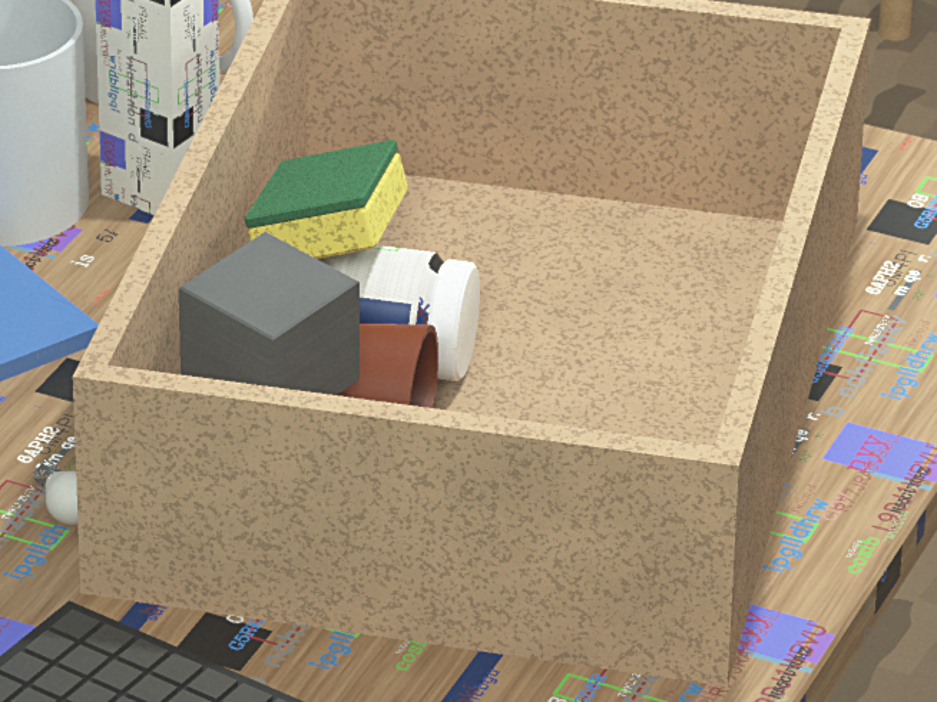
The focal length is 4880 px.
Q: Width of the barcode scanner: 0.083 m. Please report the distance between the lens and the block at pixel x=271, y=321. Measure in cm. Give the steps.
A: Actual size ≈ 8.4 cm
Opposite edges: (180, 297), (358, 321)
Size in the image = √((358 − 180)² + (321 − 297)²) = 180 px
Distance from the camera = focal length × actual size ÷ size in the image = 4880 × 8.4 ÷ 180 = 227.7 cm
